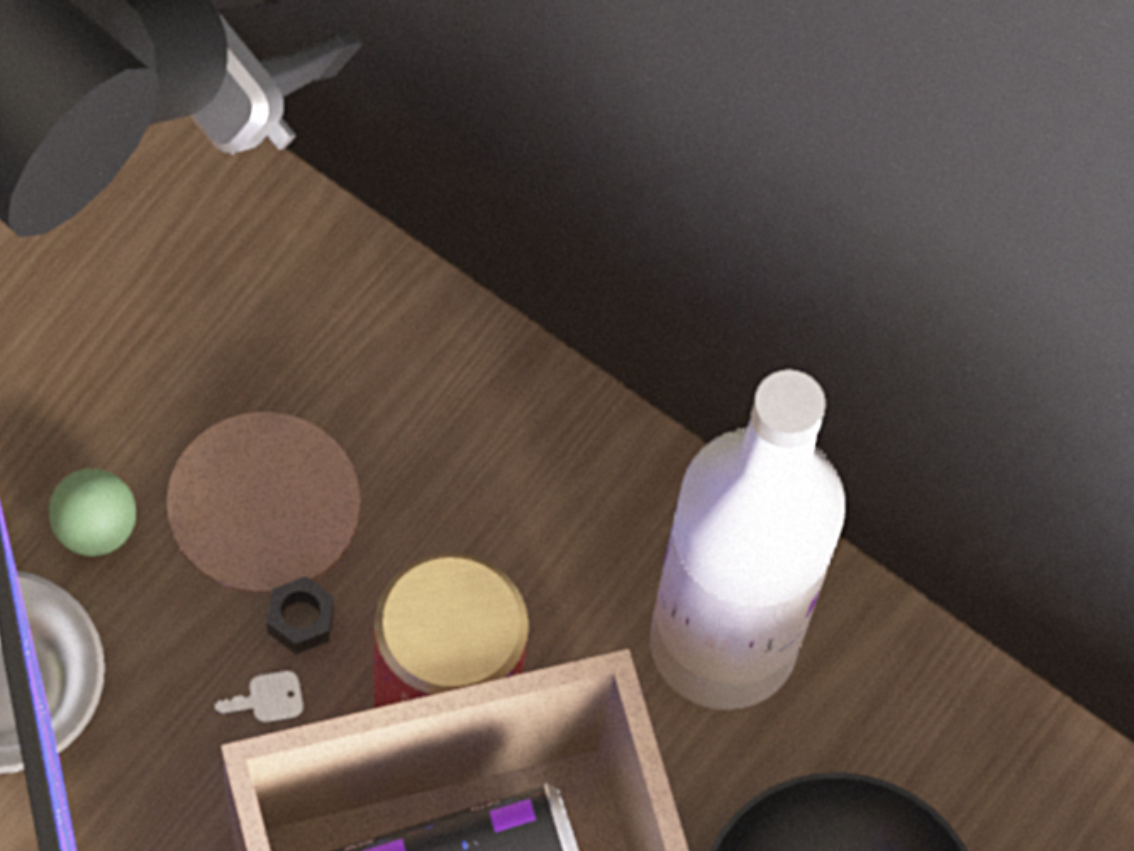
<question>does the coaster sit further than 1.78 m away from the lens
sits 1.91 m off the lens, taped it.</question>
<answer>Yes</answer>
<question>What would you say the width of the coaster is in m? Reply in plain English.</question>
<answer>0.1 m wide.</answer>
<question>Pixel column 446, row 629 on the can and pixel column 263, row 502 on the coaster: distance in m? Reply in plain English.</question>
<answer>I get 0.18 m.</answer>
